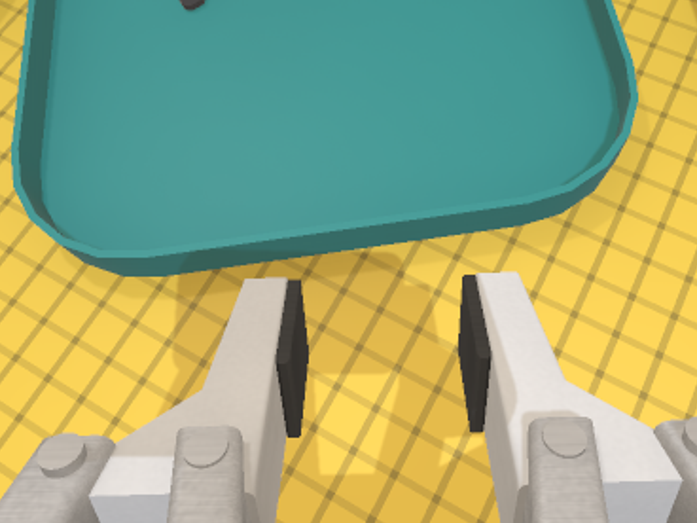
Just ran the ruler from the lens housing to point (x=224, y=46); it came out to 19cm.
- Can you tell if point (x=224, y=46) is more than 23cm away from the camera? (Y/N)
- N
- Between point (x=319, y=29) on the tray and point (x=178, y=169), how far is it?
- 6cm
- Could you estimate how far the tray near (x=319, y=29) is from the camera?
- 19cm
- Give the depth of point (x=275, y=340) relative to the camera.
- 8cm
